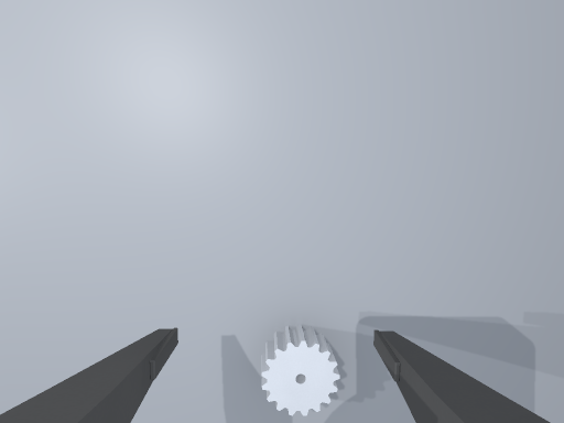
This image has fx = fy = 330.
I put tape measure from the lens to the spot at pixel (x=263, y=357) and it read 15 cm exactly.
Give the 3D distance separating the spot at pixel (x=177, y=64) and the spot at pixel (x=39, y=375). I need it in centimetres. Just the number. 15.5
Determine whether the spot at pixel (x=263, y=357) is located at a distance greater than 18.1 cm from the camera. no
